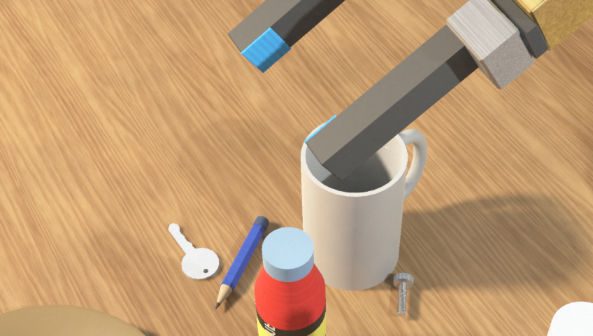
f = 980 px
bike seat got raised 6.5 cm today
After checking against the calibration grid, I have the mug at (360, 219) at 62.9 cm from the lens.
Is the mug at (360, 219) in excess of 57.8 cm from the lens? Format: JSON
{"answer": true}
